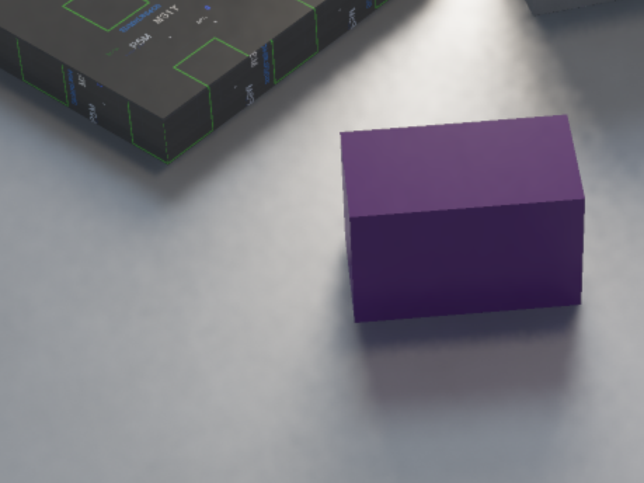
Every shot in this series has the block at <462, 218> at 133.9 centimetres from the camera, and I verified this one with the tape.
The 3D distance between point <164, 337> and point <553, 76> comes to 30.2 centimetres.
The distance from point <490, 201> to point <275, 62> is 23.2 centimetres.
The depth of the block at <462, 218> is 133.9 centimetres.
